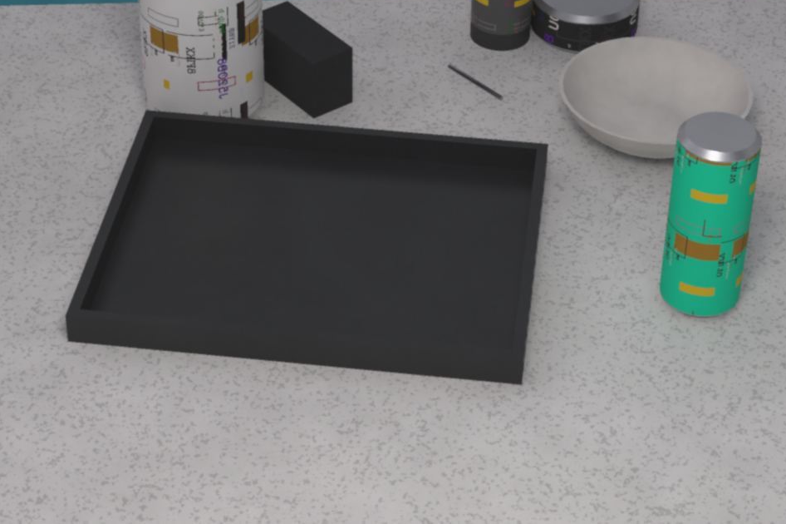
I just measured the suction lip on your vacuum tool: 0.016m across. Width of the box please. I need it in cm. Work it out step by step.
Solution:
Depth ≈ 156.5 cm
Edges: (262, 32), (352, 96)
Apparent span = √((352 − 262)² + (96 − 32)²) = 110 px
Focal length ≈ 2090 px
Physical span = depth × apparent span / focal length = 156.5 × 110 / 2090 = 8.2 cm
